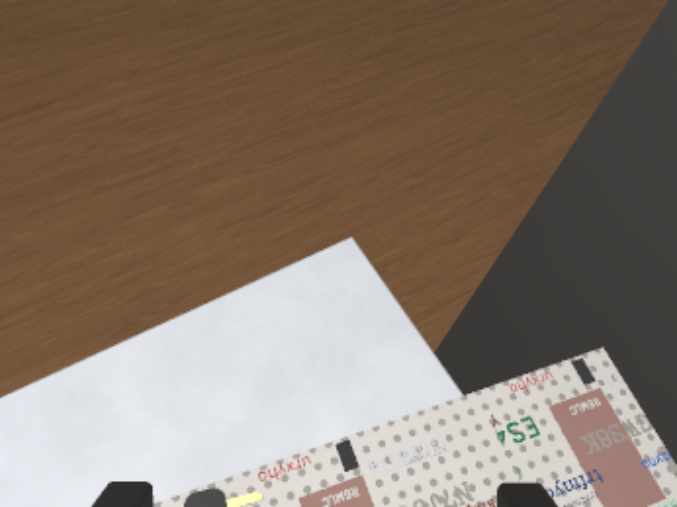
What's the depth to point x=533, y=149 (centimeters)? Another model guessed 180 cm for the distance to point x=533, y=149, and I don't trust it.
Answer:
180.9 cm.
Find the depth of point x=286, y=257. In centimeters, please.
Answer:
151.3 cm.
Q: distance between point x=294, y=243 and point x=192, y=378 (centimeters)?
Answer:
114.1 cm.
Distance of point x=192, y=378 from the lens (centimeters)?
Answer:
40.3 cm.
